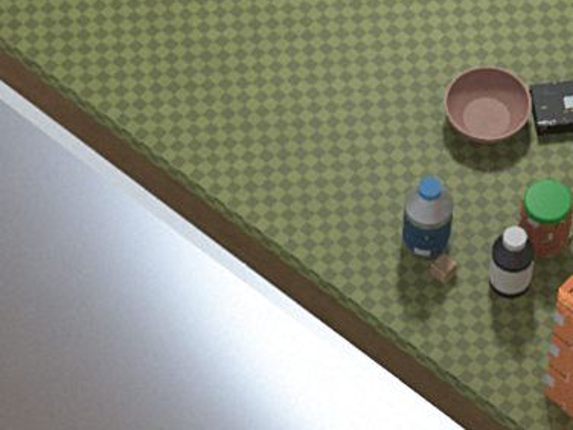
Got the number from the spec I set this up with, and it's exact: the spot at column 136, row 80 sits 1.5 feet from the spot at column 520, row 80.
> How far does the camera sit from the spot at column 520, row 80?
It's 12.9 feet away.
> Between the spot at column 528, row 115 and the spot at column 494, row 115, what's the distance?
Straight line: 0.2 feet.
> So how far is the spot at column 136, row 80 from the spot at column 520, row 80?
Straight line: 1.5 feet.
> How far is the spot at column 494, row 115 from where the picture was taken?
12.9 feet from the camera.
